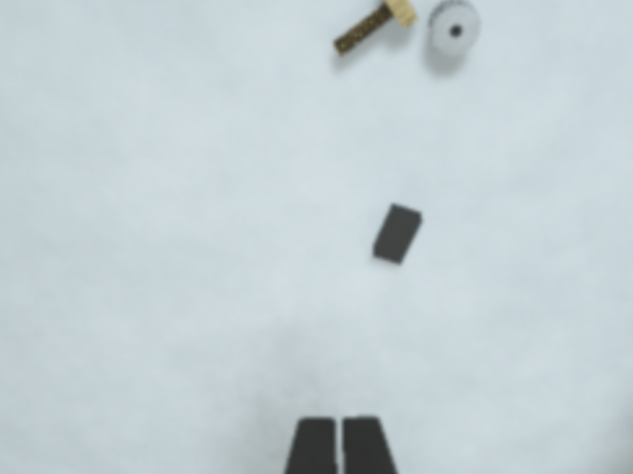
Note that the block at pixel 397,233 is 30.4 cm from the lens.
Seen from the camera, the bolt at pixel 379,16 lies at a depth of 25 cm.
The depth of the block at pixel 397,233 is 30.4 cm.
